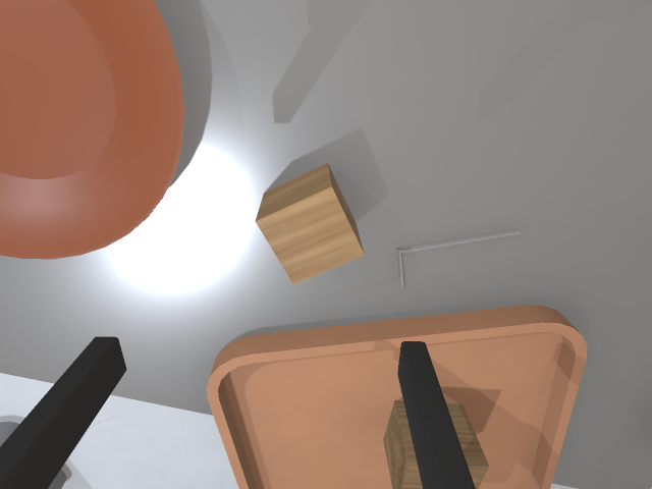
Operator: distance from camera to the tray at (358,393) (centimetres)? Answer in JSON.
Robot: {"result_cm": 26.9}
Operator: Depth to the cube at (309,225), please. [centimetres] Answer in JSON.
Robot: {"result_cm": 17.1}
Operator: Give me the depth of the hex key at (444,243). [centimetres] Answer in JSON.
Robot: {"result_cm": 21.8}
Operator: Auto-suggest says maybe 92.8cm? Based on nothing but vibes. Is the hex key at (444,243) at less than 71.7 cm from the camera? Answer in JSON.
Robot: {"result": true}
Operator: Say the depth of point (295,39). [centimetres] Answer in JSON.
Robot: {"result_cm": 17}
